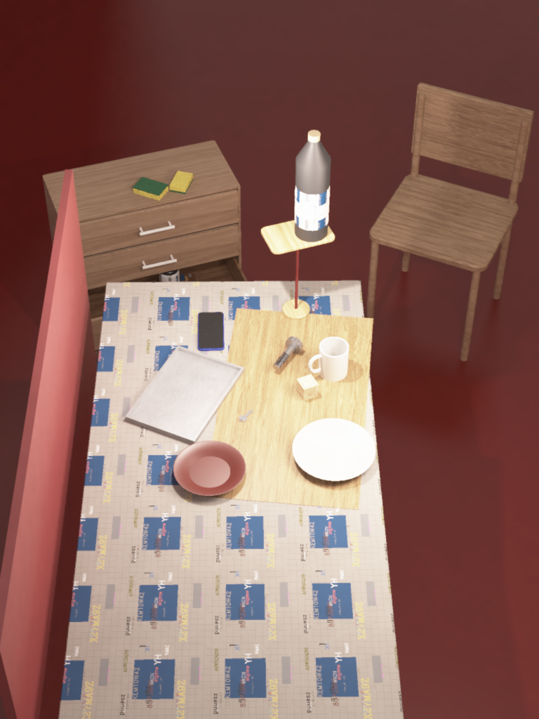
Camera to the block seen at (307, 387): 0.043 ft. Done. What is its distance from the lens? That 0.043 ft doesn't fit this picture. I'd estimate 11 ft.
